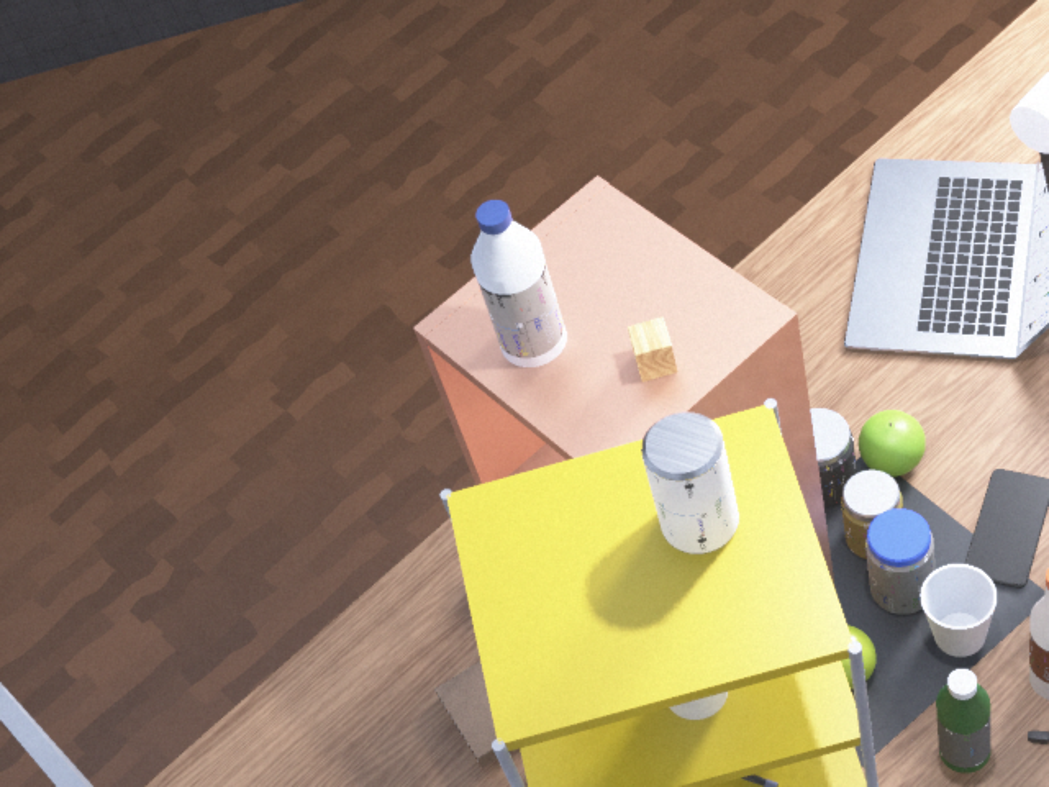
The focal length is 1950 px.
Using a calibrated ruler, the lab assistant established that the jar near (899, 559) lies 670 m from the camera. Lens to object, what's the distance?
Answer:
670 m can't be right. It looks like about 2.21 m.
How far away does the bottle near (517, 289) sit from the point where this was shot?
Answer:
1.77 m
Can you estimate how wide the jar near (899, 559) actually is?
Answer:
0.07 m
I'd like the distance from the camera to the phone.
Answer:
2.33 m
